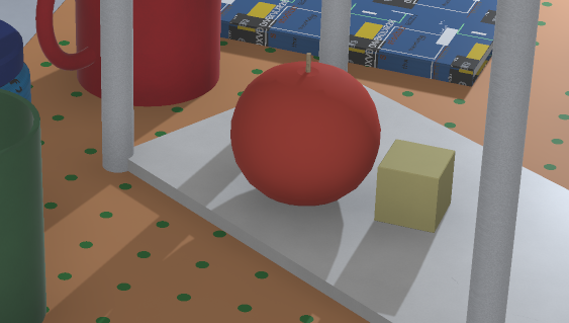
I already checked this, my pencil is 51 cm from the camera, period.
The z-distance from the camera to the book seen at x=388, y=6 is 120 cm.
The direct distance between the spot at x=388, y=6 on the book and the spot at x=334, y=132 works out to 27 cm.
